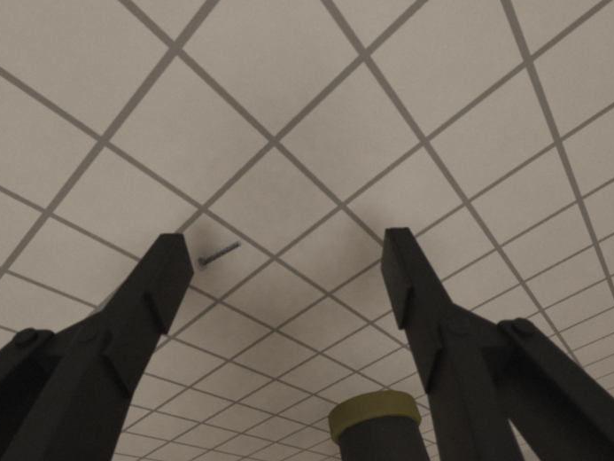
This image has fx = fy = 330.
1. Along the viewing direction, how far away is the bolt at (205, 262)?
The bolt at (205, 262) sits about 17.2 centimetres away.
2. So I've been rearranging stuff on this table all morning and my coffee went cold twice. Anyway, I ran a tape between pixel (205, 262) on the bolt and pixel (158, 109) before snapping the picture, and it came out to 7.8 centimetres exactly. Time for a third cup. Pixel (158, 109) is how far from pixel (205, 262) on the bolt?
7.8 centimetres
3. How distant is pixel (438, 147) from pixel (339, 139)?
It comes to 4.7 centimetres.
